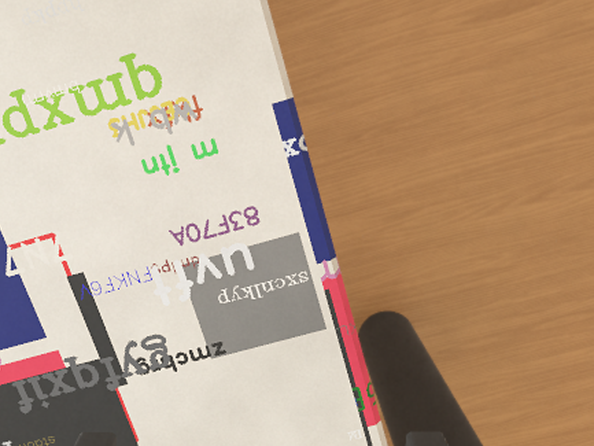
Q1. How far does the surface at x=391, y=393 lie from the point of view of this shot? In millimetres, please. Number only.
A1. 671

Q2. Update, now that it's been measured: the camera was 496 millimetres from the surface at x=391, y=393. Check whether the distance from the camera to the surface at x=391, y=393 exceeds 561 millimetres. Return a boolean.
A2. false

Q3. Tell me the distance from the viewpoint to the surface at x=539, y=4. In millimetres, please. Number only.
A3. 572

